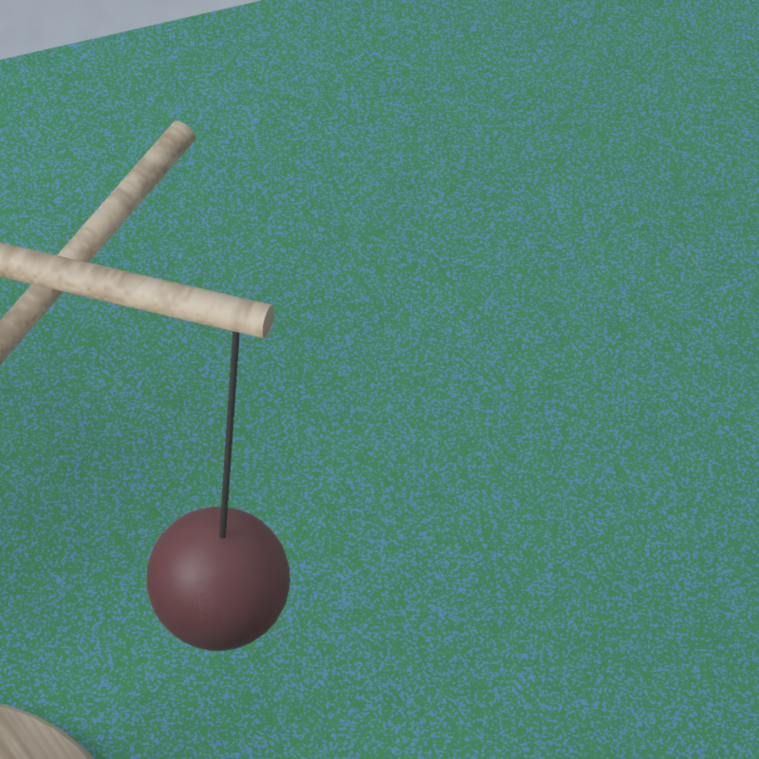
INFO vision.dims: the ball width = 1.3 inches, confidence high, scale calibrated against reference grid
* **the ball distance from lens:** 21 inches
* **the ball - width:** 1.3 inches
